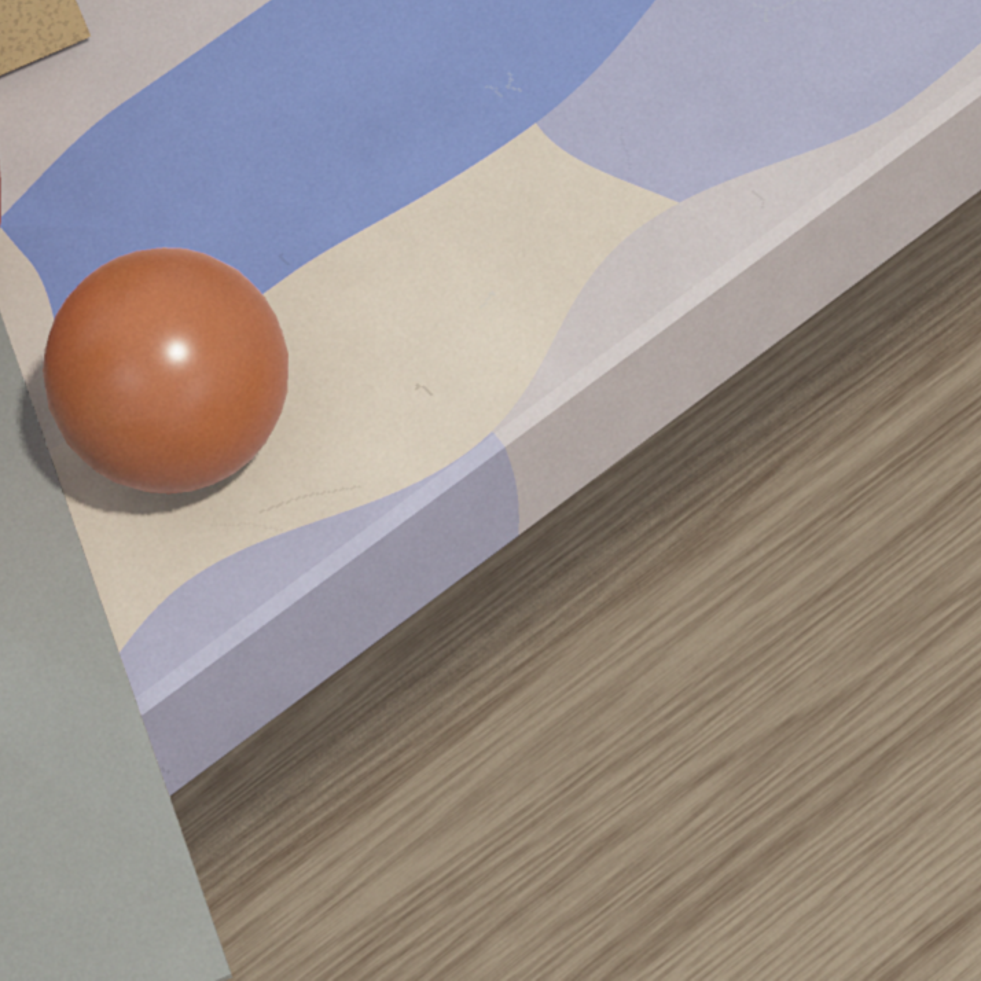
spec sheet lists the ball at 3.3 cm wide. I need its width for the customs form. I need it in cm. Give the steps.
Physical span ≈ 3.3 cm (your figure)
No estimate is needed, so the answer is 3.3 cm.
